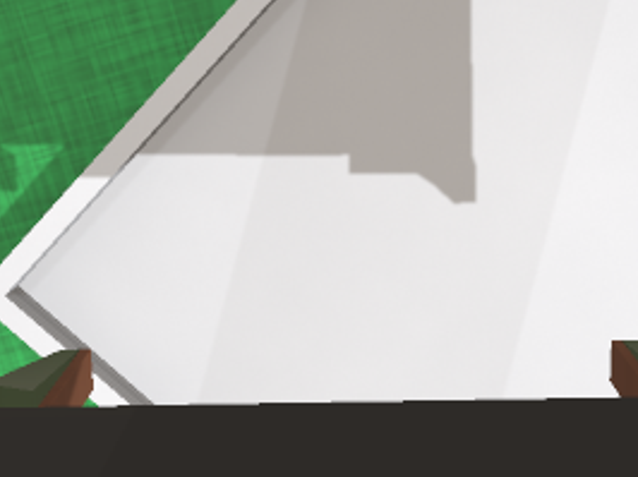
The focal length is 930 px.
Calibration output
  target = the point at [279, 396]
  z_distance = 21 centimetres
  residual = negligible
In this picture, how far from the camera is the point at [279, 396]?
21 centimetres
